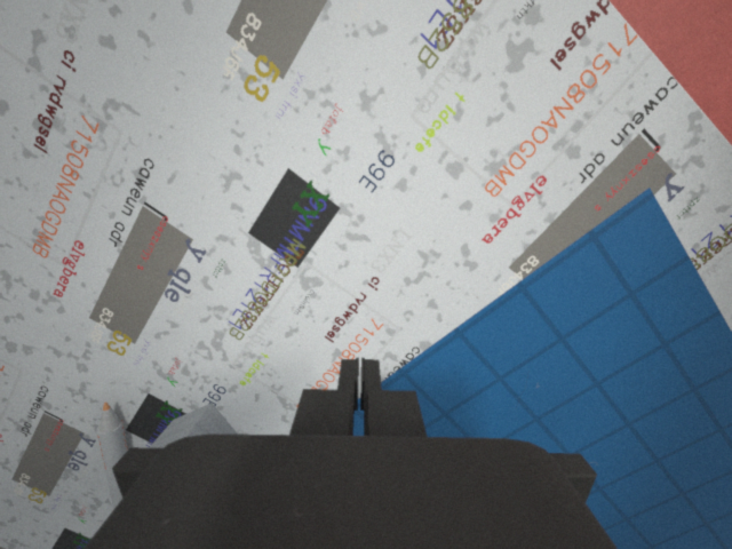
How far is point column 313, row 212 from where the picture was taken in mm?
around 139 millimetres
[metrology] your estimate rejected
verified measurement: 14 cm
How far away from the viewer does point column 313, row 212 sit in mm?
140 millimetres
